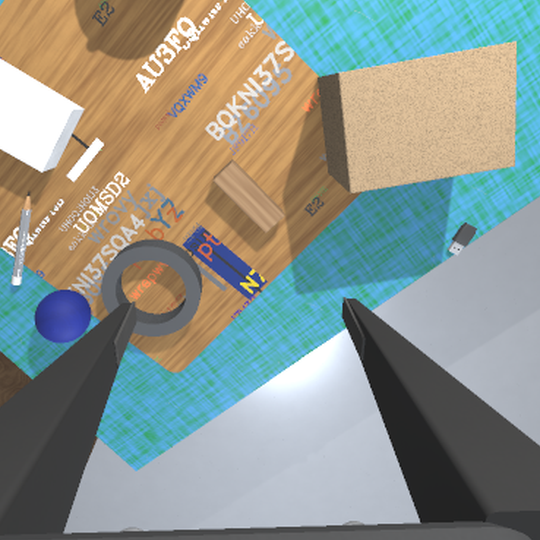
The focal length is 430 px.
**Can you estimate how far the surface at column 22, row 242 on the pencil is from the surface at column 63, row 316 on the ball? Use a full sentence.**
From the surface at column 63, row 316 on the ball to the surface at column 22, row 242 on the pencil it is 9.5cm.

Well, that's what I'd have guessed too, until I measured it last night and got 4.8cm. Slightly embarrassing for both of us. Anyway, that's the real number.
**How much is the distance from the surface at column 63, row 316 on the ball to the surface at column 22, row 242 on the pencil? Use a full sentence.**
As the crow flies, the surface at column 63, row 316 on the ball to the surface at column 22, row 242 on the pencil is 4.8cm.

